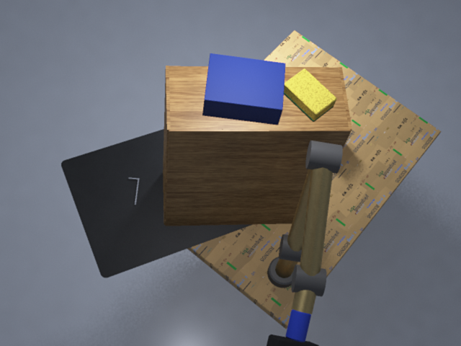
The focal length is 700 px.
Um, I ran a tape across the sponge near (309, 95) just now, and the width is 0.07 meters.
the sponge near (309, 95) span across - 0.07 meters.
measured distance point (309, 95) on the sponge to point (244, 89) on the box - 0.14 meters.
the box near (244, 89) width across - 0.16 meters.
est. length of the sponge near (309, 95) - 0.11 meters.
